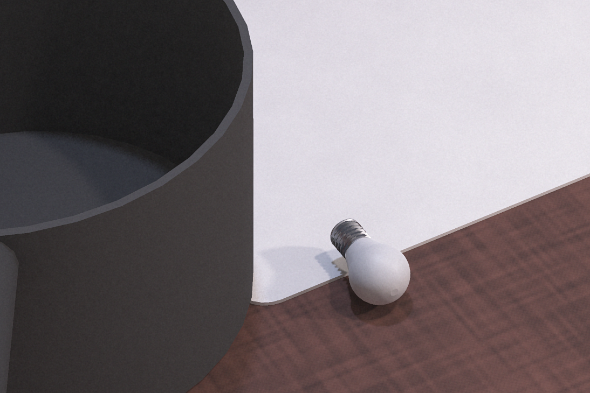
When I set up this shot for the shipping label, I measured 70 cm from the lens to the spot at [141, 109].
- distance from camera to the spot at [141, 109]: 70 cm
